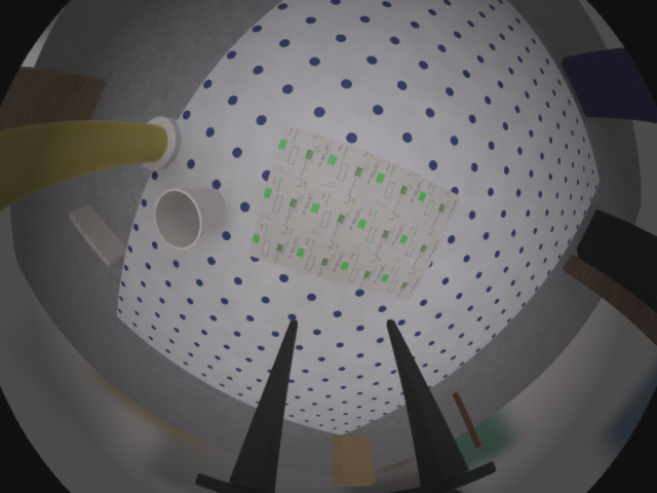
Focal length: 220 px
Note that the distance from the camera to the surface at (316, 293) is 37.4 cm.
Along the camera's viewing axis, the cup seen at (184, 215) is 28 cm out.
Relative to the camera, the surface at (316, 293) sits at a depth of 37.4 cm.
